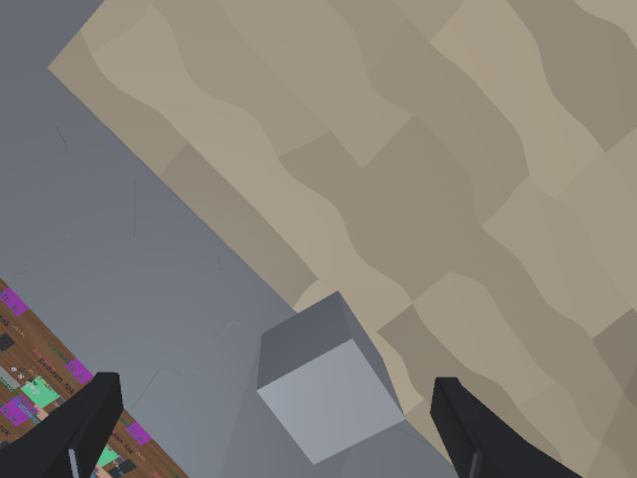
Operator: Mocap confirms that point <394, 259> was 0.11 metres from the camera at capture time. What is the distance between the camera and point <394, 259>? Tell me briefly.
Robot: 0.11 metres from the camera.
